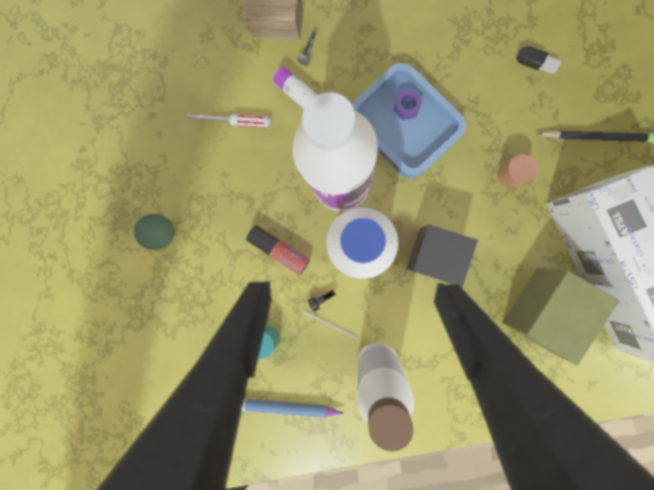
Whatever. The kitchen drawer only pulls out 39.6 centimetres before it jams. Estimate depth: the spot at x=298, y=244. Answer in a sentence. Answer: The depth at the spot at x=298, y=244 is 37.1 centimetres.
